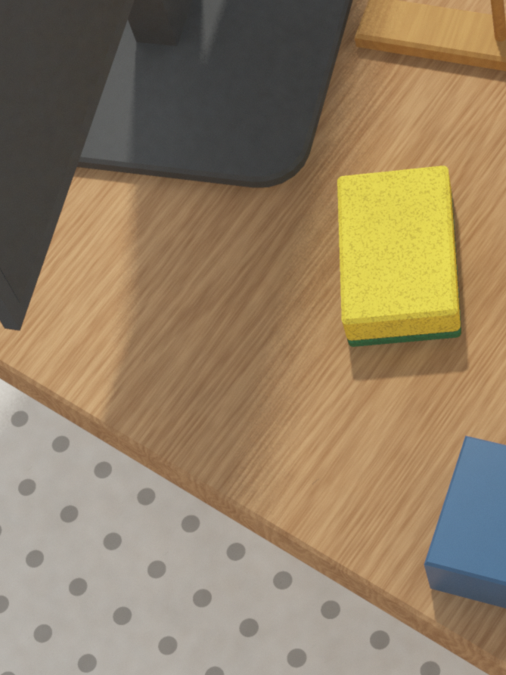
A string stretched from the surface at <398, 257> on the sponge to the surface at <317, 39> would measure 16.3 cm.
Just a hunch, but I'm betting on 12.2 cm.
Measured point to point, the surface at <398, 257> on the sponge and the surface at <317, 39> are 16.3 cm apart.
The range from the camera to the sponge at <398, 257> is 95 cm.
